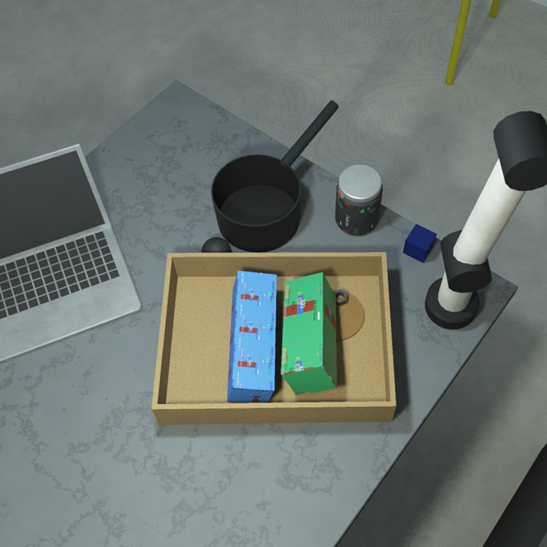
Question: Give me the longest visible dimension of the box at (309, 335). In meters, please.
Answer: 0.21

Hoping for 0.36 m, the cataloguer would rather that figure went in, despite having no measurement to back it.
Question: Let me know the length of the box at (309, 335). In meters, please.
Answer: 0.21

